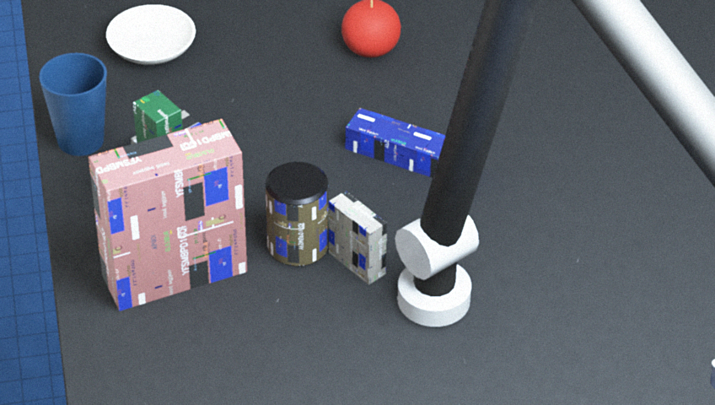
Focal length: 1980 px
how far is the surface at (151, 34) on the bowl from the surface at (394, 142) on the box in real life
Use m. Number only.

0.41

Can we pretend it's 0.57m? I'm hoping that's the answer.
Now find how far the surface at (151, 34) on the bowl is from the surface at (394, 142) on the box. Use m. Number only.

0.41

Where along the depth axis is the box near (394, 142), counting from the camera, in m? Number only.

2.48

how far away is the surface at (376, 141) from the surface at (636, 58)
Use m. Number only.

0.75

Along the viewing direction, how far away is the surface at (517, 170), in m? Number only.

2.5

